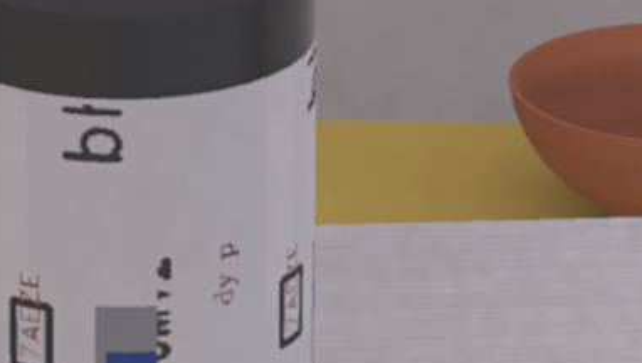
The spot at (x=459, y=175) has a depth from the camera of 280.1 centimeters.
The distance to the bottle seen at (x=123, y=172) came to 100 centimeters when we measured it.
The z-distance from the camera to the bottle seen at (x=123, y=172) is 100 centimeters.
